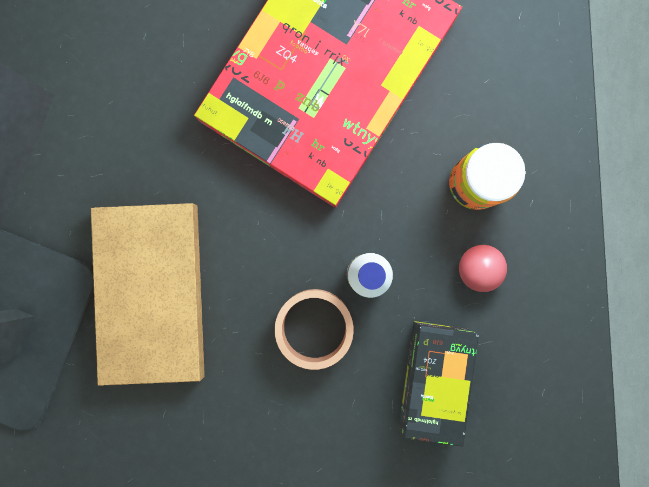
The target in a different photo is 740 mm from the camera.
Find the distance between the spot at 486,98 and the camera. 1049 mm
